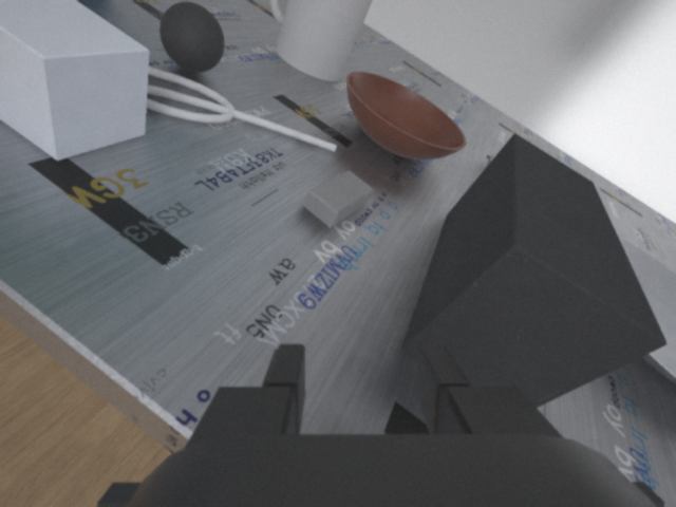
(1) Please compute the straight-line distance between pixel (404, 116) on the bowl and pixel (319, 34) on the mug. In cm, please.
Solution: approximately 13 centimetres
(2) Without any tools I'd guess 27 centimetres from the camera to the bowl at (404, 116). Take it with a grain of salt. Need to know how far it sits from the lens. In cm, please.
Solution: approximately 40 centimetres
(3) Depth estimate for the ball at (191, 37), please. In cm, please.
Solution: approximately 26 centimetres
